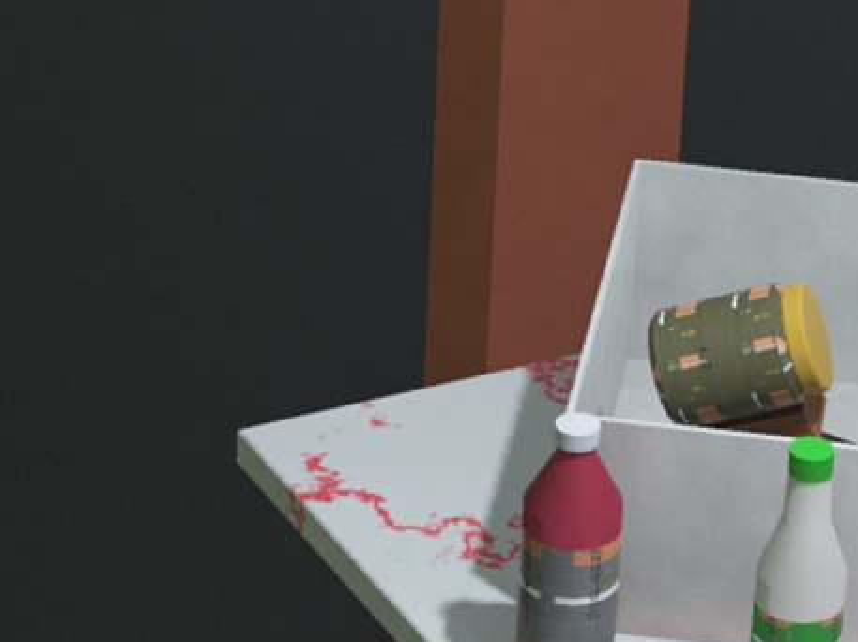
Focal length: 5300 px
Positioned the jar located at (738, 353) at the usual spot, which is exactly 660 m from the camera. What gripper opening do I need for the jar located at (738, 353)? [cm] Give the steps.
660 m can't be right, so I'll go by the picture.
Depth ≈ 366.1 cm
Endpoints: (726, 296), (752, 411)
Span in pixels = √((752 − 726)² + (411 − 296)²) = 118 px
Actual span = depth × span in pixels / focal length = 366.1 × 118 / 5300 = 8.2 cm
